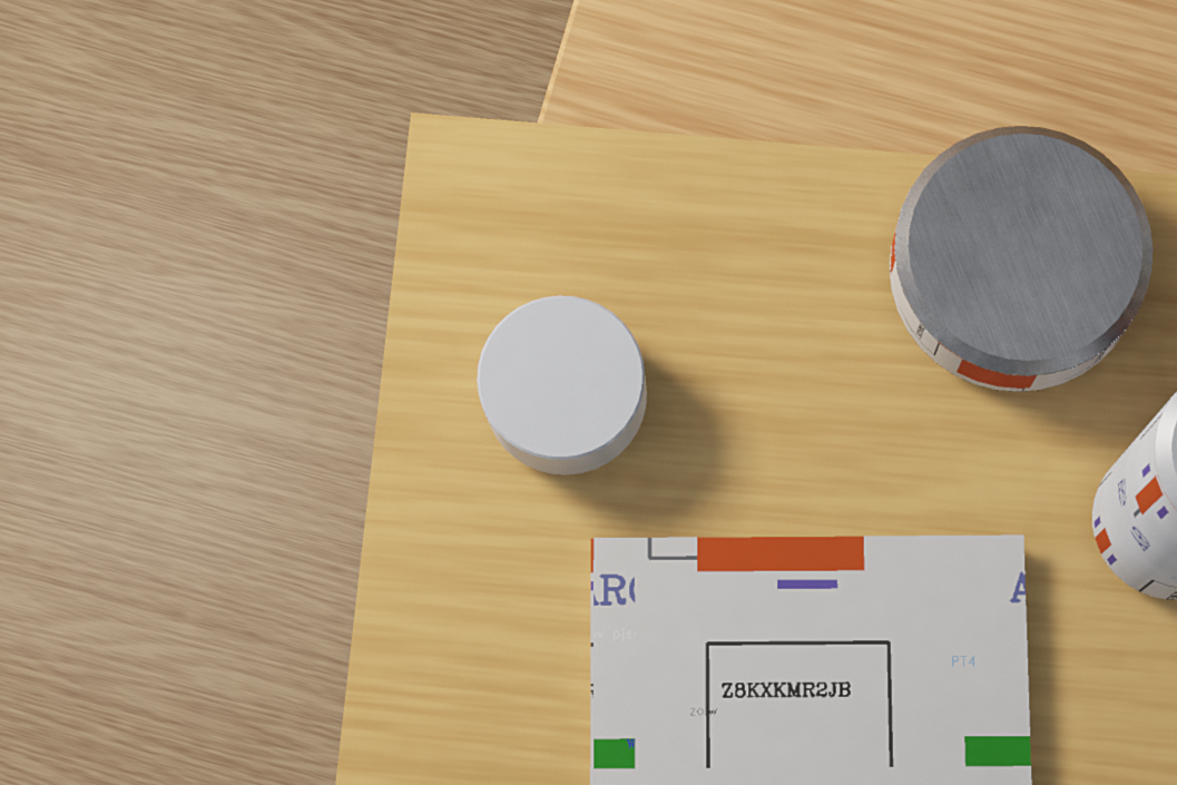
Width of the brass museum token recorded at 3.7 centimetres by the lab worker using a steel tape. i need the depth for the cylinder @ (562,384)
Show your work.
Real span ≈ 5.4 cm
Opposite edges: (479, 395), (643, 375)
Span in the image = √((643 - 479)² + (395 - 375)²) = 165 px
Focal length ≈ 2640 px
Distance from the camera = focal length · real span / span in the image = 2640 · 5.4 / 165 = 86.4 cm
